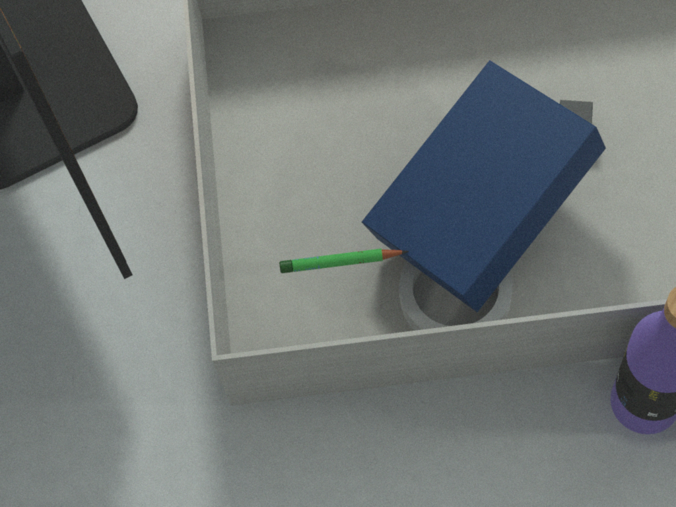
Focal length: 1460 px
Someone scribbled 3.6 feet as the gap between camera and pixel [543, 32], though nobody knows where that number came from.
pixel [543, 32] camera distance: 4.6 feet
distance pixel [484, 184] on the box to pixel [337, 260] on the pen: 0.5 feet
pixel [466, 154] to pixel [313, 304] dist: 0.6 feet
